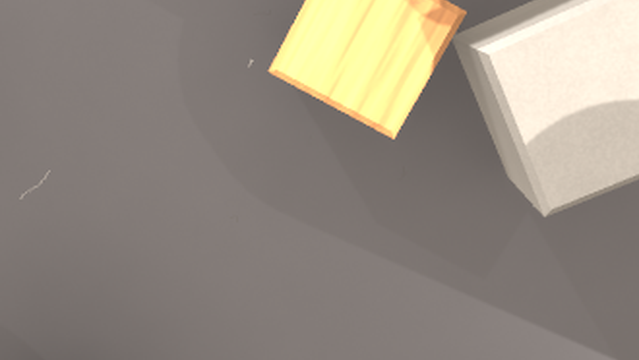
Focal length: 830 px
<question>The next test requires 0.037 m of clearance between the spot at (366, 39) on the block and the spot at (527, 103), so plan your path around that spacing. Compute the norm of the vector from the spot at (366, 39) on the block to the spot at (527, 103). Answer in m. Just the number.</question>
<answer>0.033</answer>
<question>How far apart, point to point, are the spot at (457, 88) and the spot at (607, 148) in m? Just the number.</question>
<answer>0.043</answer>
